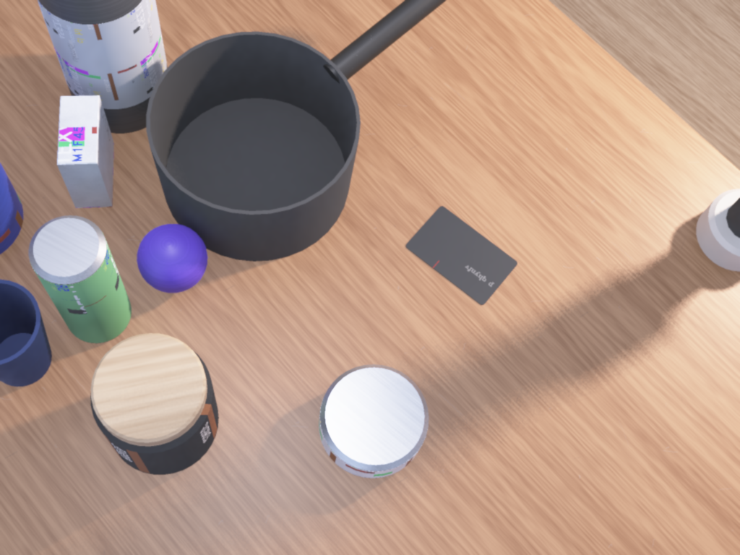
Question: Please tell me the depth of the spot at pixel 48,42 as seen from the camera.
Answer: 891 mm

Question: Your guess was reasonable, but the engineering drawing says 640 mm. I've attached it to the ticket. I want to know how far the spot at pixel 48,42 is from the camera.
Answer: 640 mm

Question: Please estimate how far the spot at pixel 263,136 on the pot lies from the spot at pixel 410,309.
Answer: 149 mm

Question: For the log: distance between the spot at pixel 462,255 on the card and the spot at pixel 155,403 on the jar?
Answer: 221 mm

